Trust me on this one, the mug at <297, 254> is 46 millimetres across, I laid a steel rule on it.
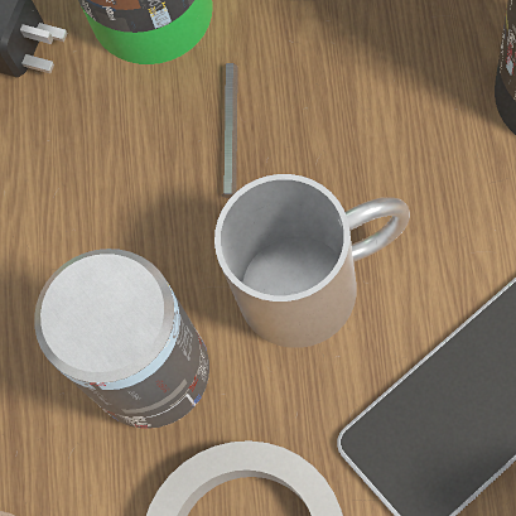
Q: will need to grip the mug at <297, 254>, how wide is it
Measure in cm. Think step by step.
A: True size = 4.6 cm (your figure)
Answer: 4.6 cm
